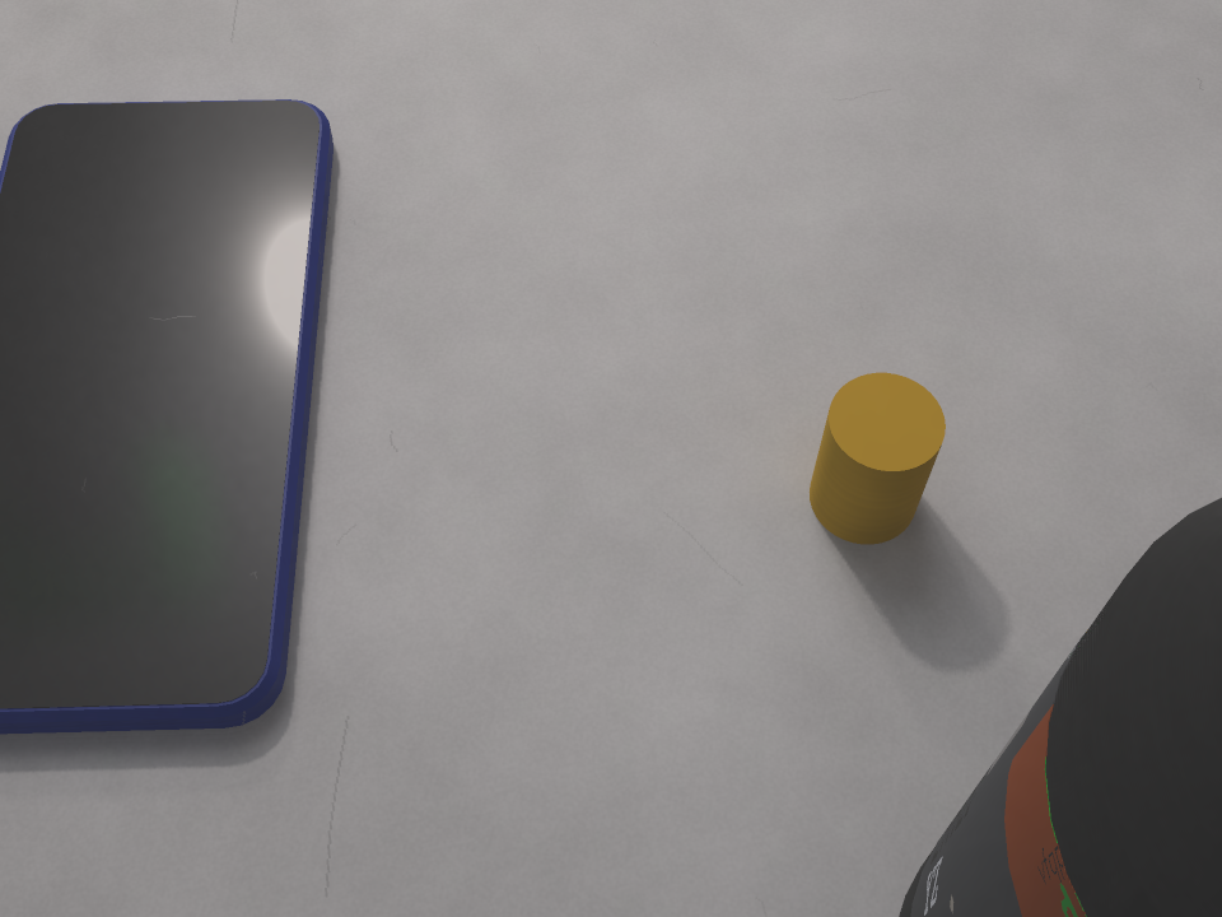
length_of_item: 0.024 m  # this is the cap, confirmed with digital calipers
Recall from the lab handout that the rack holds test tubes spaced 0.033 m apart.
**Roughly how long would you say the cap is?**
0.024 m

